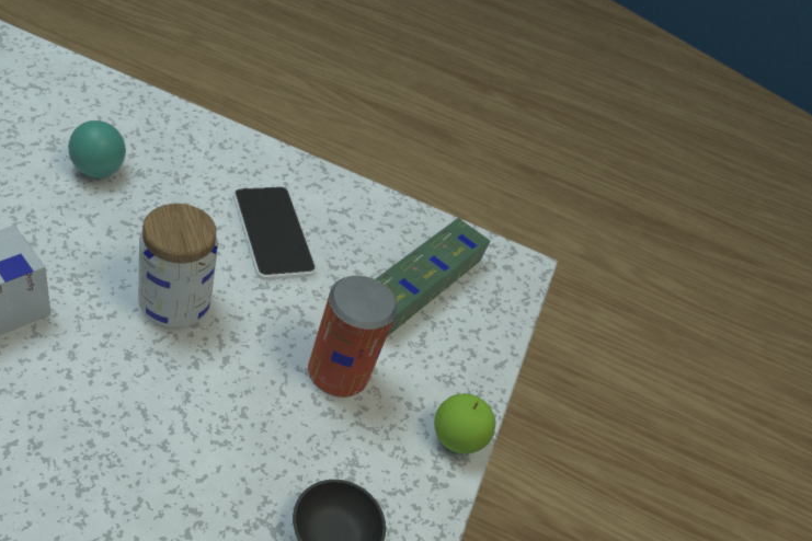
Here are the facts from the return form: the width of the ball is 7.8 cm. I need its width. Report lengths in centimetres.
Edge to edge, the ball spans 7.8 cm.

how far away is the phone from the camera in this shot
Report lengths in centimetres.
The phone has a depth from the camera of 113.9 cm.

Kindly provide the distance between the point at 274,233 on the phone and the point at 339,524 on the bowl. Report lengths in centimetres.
The 3D distance between the point at 274,233 on the phone and the point at 339,524 on the bowl comes to 44.7 cm.

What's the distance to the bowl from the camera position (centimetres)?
Along the camera's viewing axis, the bowl is 88.1 cm out.

